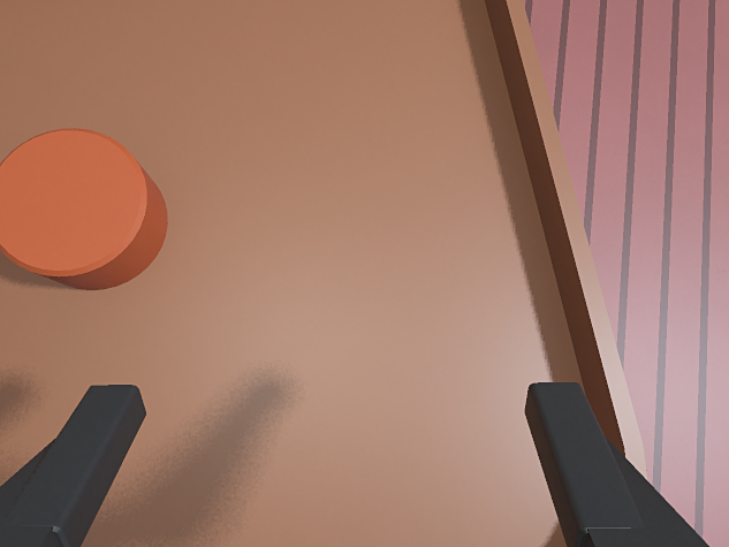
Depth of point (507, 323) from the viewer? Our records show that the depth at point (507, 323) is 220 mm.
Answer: 220 mm
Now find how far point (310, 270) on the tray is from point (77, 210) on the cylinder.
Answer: ~84 mm
